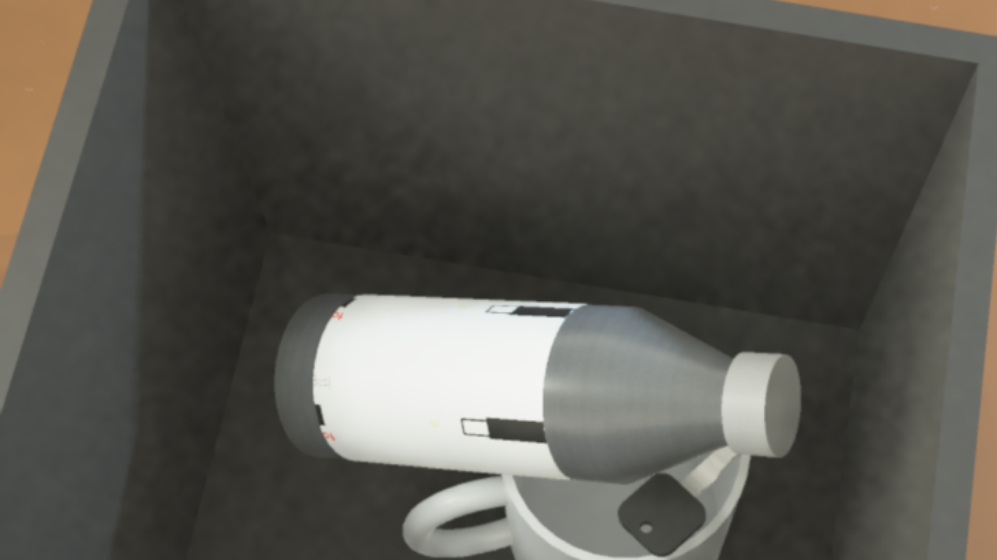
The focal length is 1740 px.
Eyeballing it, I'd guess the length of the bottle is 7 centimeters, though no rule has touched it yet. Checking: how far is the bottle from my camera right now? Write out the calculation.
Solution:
Actual span ≈ 16.6 cm
Edges: (275, 372), (798, 407)
Apparent span = √((798 - 275)² + (407 - 372)²) = 524 px
Distance from the camera = focal length · actual span / apparent span = 1740 · 16.6 / 524 = 55.1 cm
